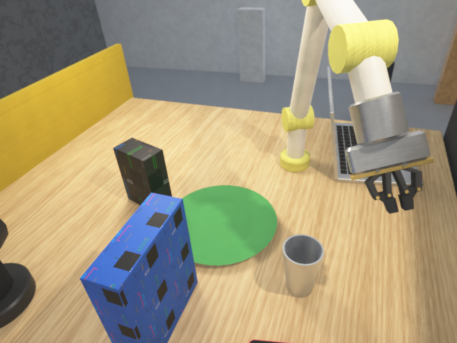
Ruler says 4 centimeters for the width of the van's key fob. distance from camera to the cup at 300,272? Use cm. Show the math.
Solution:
Actual size ~ 5.7 cm
Edges: (284, 266), (319, 266)
Apparent size = 319 - 284 = 35 px
Focal length ~ 340 px
Distance from the camera = focal length * actual size / apparent size = 340 * 5.7 / 35 = 55.4 cm
